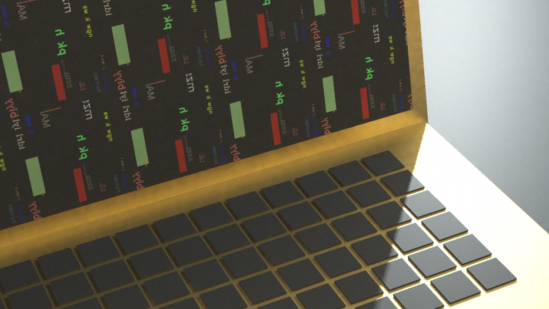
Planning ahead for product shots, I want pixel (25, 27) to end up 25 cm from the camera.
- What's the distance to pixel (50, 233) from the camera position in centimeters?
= 53
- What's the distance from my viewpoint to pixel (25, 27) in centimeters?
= 50
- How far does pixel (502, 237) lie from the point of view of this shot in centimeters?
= 52
